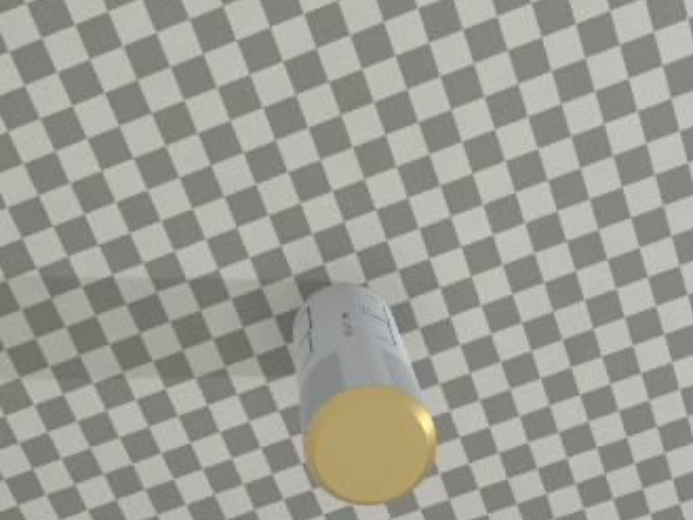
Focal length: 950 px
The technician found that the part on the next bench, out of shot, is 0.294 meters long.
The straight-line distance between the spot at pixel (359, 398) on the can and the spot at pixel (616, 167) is 0.205 meters.
